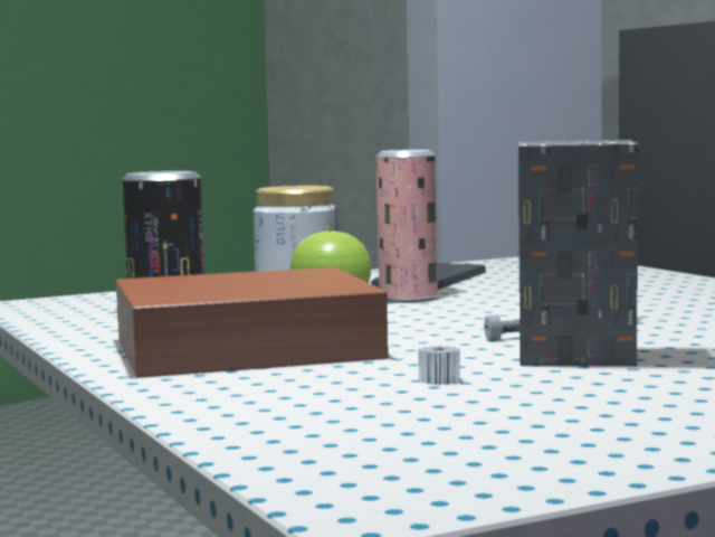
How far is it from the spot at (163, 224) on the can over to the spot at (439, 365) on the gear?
350 mm
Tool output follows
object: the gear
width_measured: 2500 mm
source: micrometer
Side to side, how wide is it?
Roughly 26 mm. The 2500 mm figure must have the wrong number or unit.
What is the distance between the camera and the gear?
810 mm
